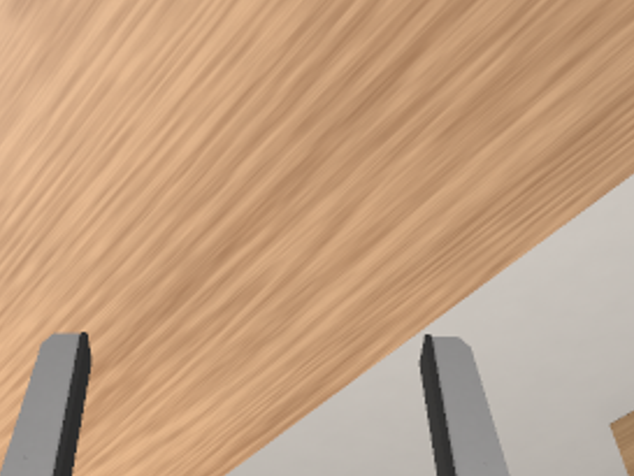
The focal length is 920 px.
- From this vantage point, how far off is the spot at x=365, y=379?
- 76.8 in
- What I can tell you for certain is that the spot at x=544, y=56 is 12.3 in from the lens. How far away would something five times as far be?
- 61.5 in
